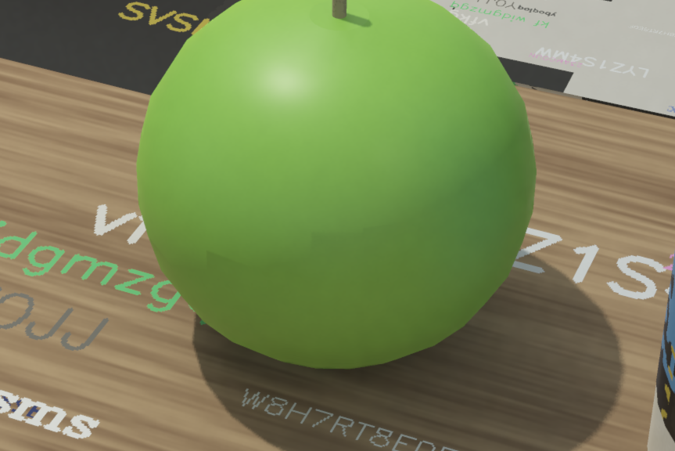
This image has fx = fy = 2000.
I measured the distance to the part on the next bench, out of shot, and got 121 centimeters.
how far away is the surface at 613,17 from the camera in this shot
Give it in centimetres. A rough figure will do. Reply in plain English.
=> I'd say 47 centimeters.
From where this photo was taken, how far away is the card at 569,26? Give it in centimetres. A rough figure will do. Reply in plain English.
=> Looks like 47 centimeters.
